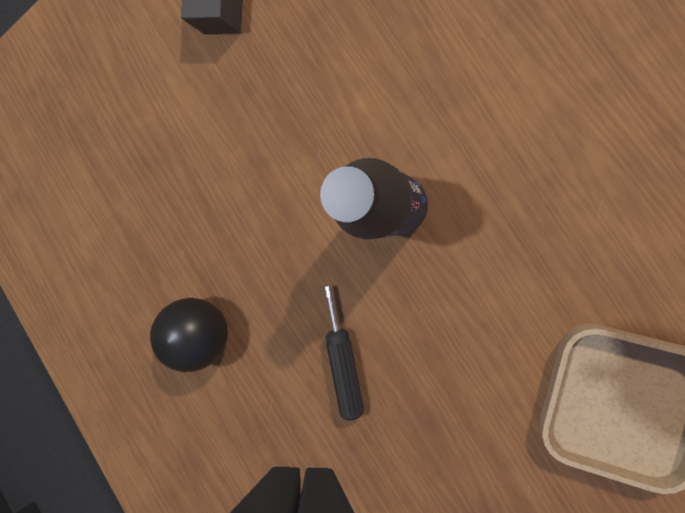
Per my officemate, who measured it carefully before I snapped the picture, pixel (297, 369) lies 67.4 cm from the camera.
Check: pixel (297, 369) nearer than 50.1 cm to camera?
no
